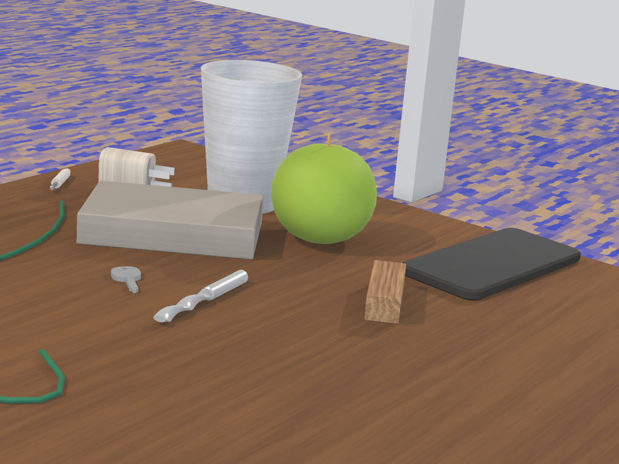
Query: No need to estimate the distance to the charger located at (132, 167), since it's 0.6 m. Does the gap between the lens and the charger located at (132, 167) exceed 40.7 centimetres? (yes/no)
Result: yes
